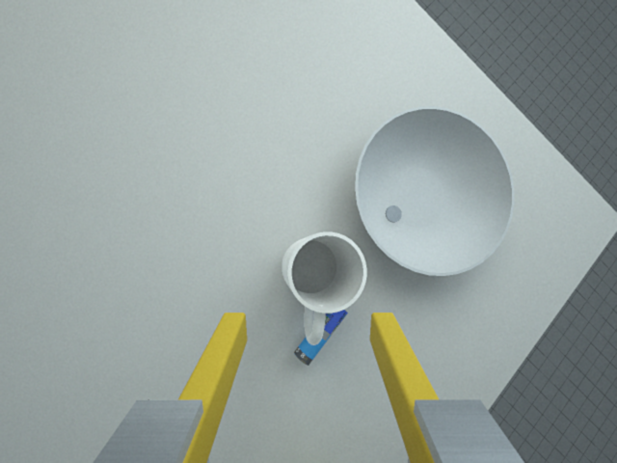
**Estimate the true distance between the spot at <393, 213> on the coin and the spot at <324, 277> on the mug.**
4.4 inches

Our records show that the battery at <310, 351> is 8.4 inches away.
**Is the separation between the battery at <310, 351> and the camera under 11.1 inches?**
yes

